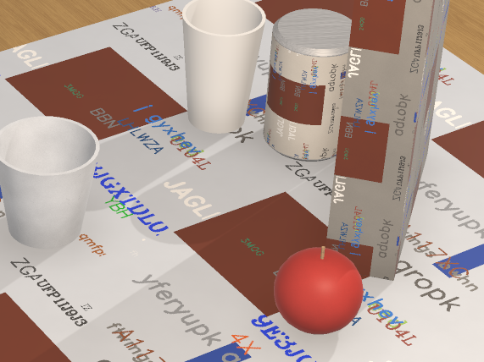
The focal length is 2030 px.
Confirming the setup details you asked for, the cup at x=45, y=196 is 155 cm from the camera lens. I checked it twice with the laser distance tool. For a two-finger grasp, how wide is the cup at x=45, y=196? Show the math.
Distance from the camera: about 155.0 cm (given)
Edges: (2, 190), (93, 172)
Size in pixels = sqrt((93 - 2)^2 + (190 - 172)^2) = 93 px
Physical size = distance from the camera * size in pixels / focal length = 155.0 * 93 / 2030 = 7.1 cm
